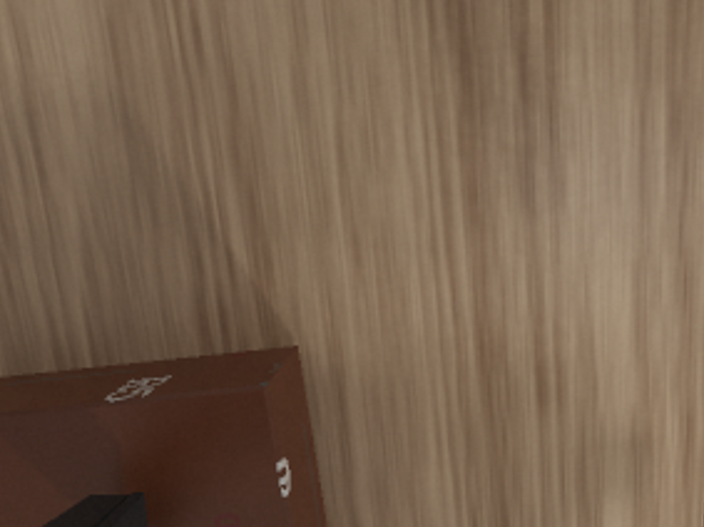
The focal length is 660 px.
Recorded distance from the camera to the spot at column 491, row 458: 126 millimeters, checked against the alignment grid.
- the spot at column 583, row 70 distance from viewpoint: 115 millimeters
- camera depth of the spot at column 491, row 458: 126 millimeters
